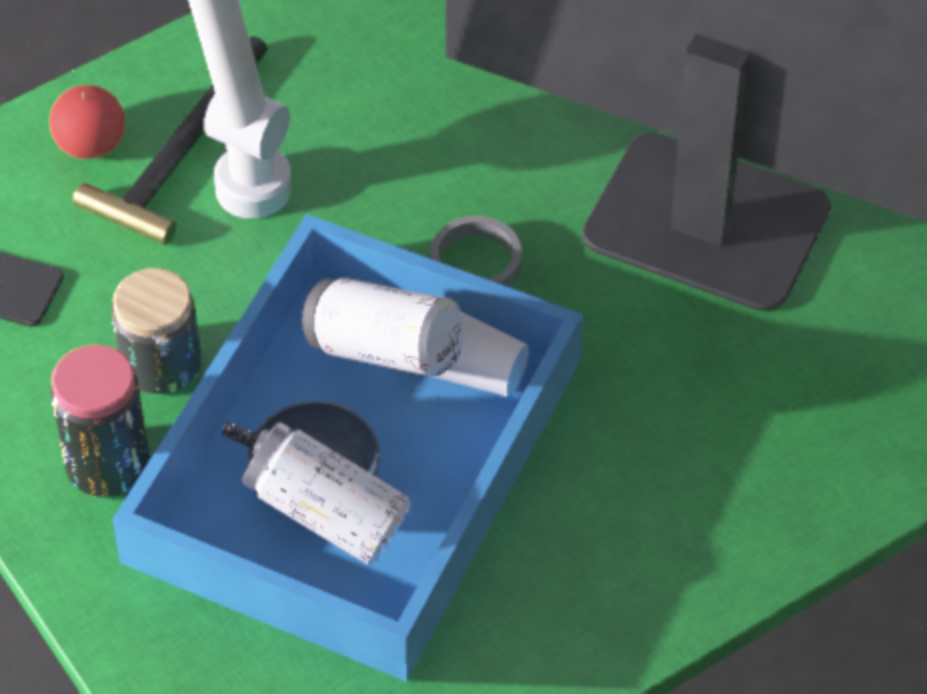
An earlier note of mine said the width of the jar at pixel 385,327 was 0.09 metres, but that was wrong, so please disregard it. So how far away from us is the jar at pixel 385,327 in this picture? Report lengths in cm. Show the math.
Physical size ≈ 7.2 cm
Opposite edges: (376, 362), (391, 288)
Apparent size = √((391 - 376)² + (362 - 288)²) = 76 px
Focal length ≈ 2910 px
Distance = focal length · physical size / apparent size = 2910 · 7.2 / 76 = 275.7 cm
